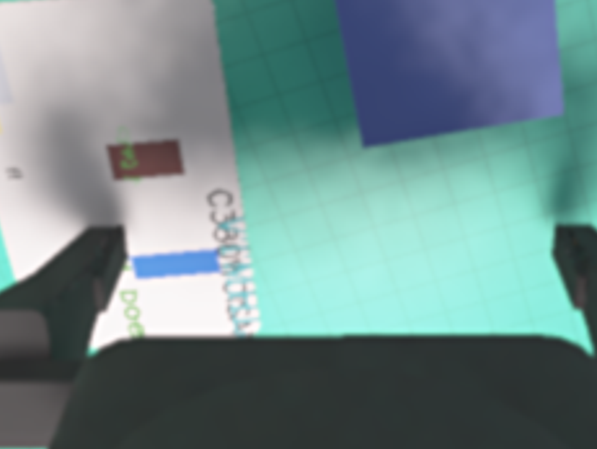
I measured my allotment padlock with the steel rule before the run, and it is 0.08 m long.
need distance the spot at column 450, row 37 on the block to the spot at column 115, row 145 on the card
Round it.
approximately 0.08 m

